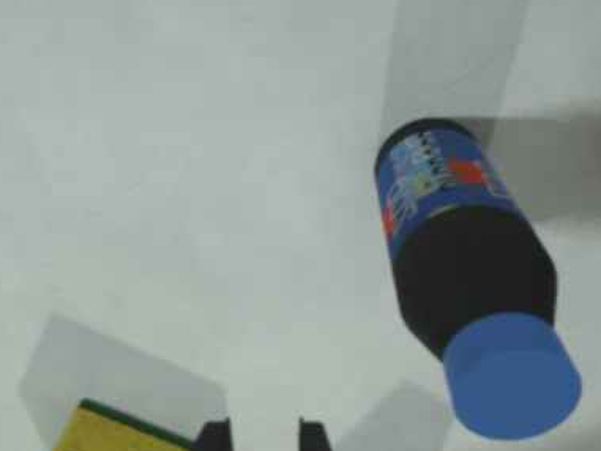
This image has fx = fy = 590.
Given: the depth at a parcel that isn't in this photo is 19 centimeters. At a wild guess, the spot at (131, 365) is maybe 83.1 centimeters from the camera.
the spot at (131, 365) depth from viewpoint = 31.6 centimeters
